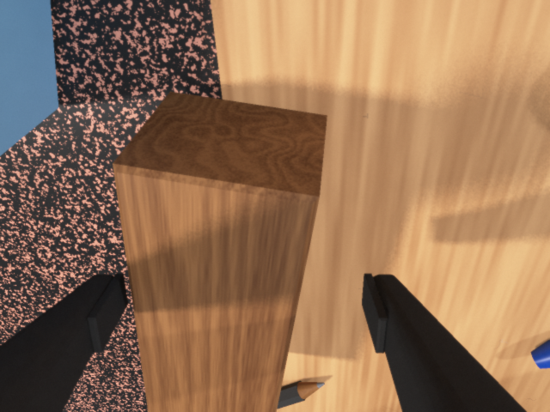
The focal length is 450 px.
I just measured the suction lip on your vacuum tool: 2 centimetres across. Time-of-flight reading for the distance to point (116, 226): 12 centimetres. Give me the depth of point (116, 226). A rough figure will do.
Depth: 12 centimetres.
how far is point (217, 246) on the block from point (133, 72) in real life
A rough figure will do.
4 centimetres
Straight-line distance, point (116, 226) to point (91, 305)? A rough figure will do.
I get 4 centimetres.
